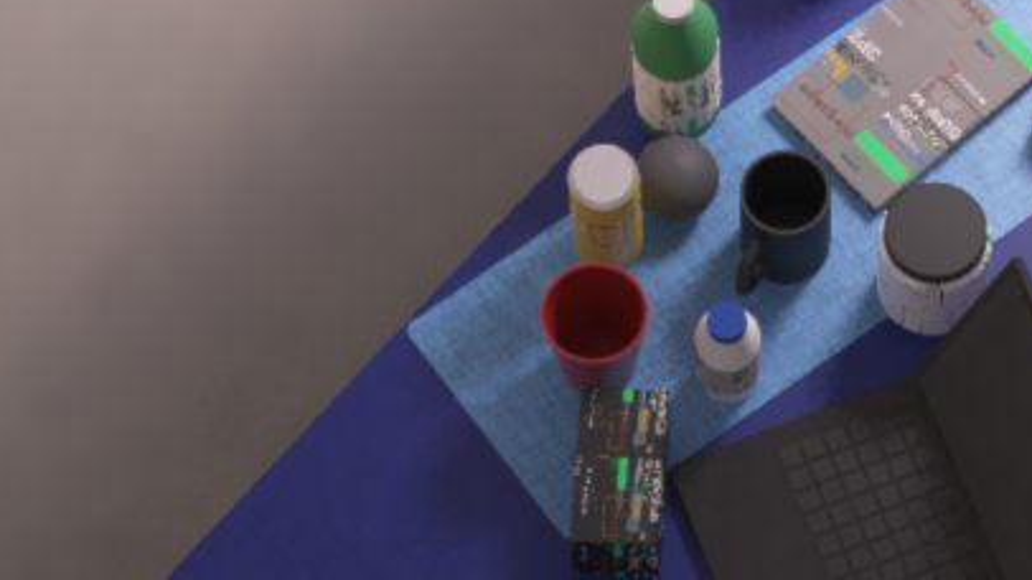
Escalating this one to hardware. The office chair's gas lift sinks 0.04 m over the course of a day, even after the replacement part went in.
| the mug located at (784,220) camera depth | 4.13 m |
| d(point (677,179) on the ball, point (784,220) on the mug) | 0.1 m |
